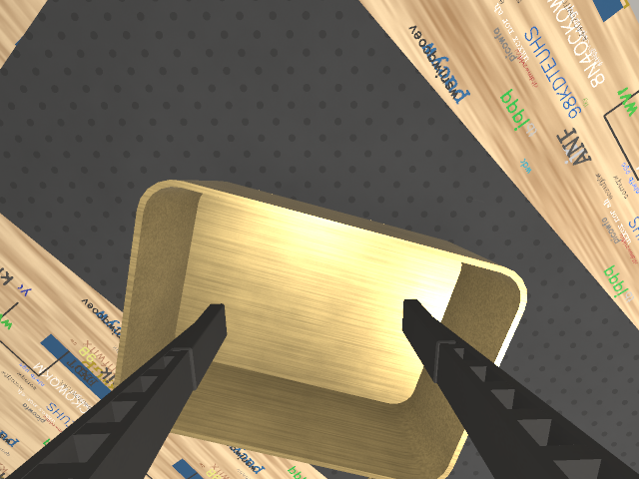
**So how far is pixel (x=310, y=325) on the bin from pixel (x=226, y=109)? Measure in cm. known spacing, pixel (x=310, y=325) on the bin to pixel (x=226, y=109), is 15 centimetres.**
15 cm.

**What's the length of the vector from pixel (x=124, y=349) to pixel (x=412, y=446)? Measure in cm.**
17.4 cm.

